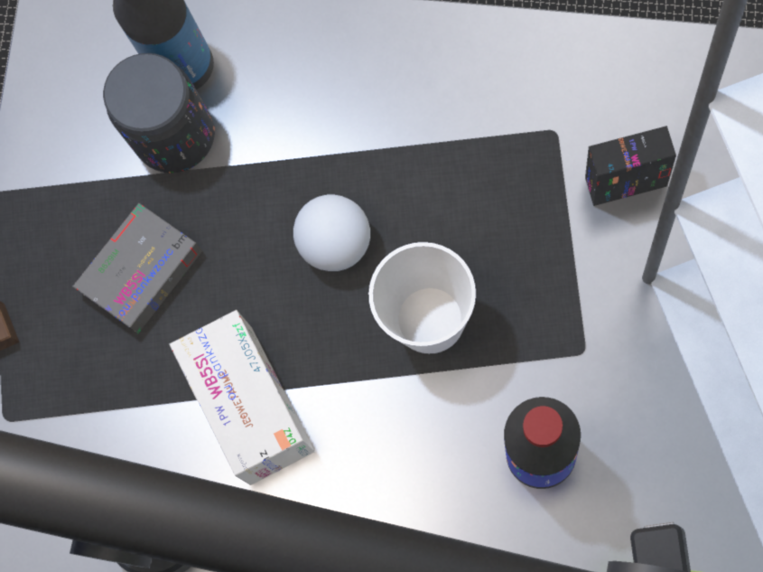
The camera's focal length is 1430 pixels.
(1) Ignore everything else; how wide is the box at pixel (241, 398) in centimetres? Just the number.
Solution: 6.7
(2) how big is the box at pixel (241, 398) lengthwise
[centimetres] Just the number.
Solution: 13.5
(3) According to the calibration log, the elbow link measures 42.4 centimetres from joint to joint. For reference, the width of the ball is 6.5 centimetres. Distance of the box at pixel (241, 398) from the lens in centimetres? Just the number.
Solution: 119.4
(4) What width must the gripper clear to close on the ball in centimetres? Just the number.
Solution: 6.5
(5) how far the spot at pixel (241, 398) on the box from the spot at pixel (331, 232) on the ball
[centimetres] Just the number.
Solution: 16.1
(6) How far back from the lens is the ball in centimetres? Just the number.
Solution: 122.6
